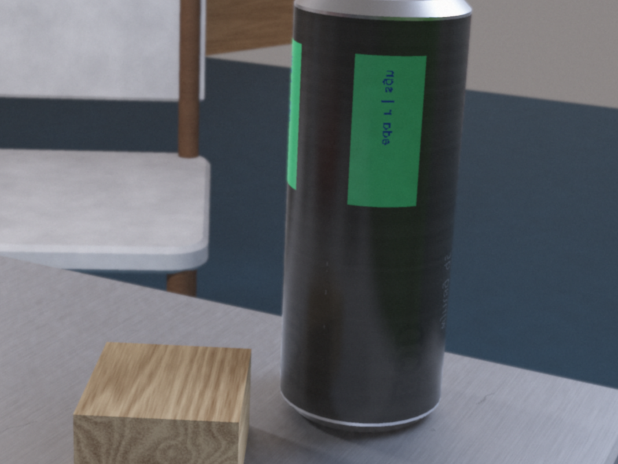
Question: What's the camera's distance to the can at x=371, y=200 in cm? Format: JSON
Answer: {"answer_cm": 35.7}

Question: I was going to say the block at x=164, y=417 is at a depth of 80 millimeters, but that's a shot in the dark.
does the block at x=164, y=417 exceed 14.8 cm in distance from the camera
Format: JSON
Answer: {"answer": true}

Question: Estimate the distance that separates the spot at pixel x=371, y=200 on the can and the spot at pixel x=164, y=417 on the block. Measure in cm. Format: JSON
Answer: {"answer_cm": 8.7}

